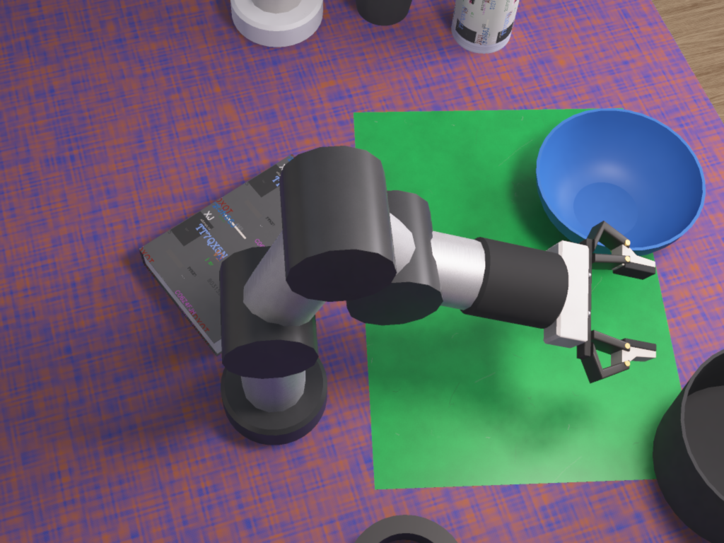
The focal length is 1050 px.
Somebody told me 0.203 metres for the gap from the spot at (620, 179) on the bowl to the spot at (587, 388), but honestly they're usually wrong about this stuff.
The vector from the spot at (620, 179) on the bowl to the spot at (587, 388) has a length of 0.247 metres.
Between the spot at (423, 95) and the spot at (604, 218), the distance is 0.246 metres.
